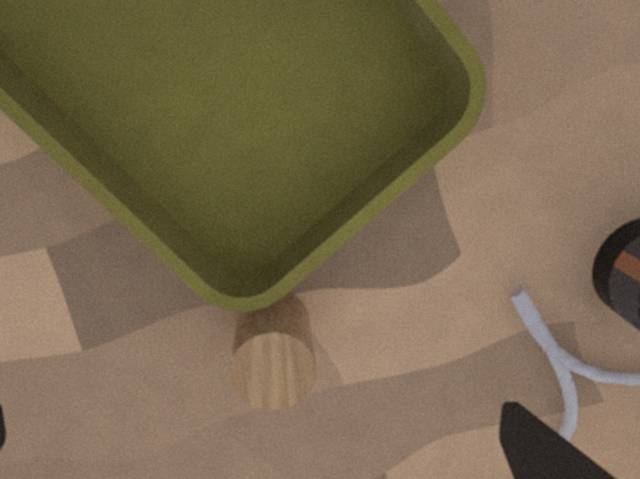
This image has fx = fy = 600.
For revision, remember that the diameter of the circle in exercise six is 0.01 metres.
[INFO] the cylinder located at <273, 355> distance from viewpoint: 0.228 metres
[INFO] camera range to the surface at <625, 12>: 0.243 metres
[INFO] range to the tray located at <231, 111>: 0.24 metres
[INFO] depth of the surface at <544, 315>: 0.281 metres
